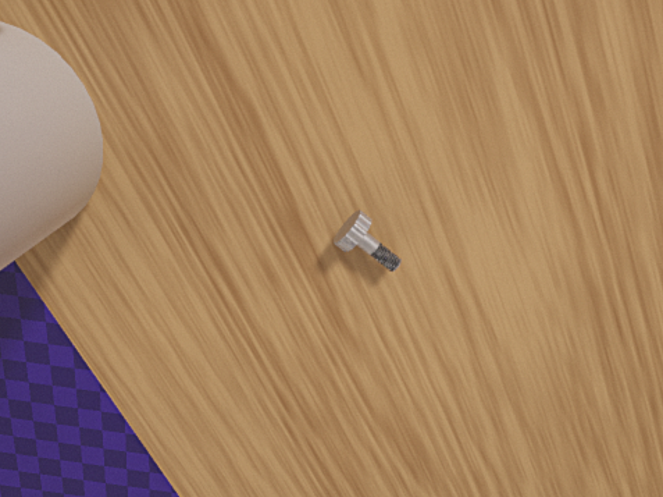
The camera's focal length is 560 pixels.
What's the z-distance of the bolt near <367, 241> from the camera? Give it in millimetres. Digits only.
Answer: 190
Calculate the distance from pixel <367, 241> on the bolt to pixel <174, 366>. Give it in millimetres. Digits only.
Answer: 97
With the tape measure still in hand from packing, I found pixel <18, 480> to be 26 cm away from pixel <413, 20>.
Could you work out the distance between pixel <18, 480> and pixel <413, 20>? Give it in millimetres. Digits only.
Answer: 260
